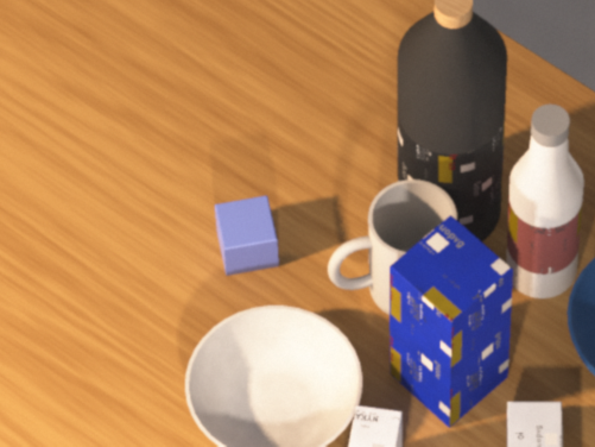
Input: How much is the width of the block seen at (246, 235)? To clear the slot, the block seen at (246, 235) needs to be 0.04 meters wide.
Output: About 0.05 meters.
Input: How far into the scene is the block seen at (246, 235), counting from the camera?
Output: About 3.14 meters.
